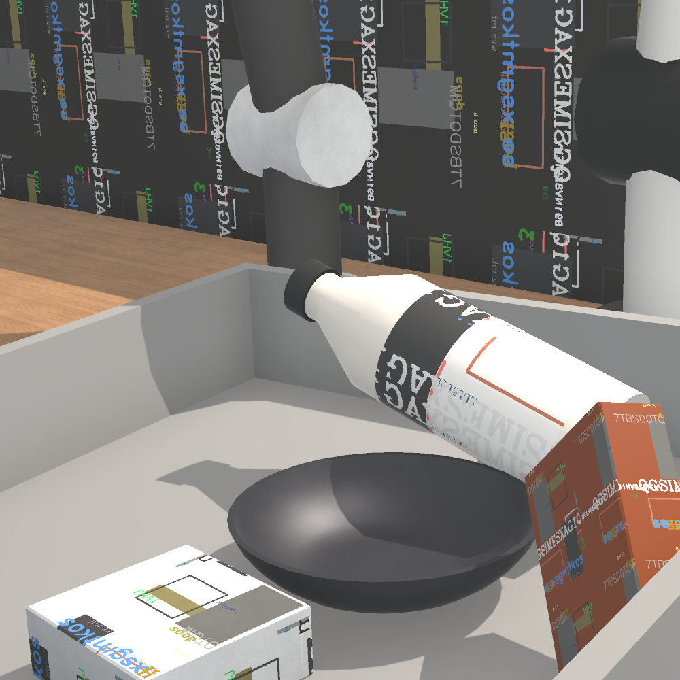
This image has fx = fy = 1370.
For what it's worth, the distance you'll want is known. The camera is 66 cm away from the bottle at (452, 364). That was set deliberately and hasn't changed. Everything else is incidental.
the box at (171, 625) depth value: 52.8 cm.
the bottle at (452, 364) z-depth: 66 cm.
